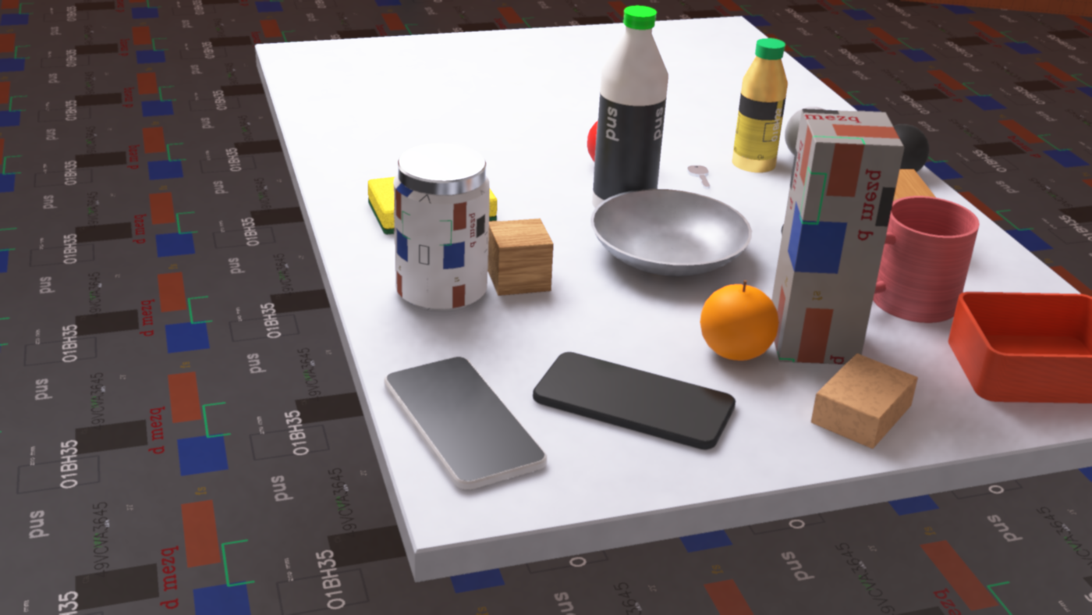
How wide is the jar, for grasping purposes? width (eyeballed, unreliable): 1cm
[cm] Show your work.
Distance from the camera ≈ 113.0 cm
Edge pixels: (394, 227), (488, 227)
Size in the image = 488 − 394 = 94 px
Focal length ≈ 1320 px
Actual size = distance from the camera × size in the image ÷ focal length = 113.0 × 94 ÷ 1320 = 8.0 cm
